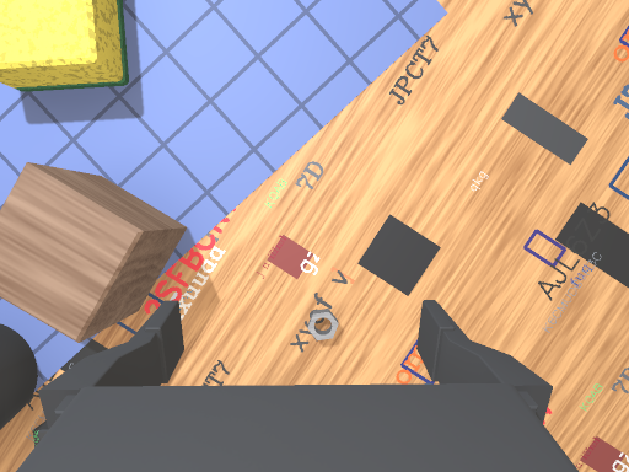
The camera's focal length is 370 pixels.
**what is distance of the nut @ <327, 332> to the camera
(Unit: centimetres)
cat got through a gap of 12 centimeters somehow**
22

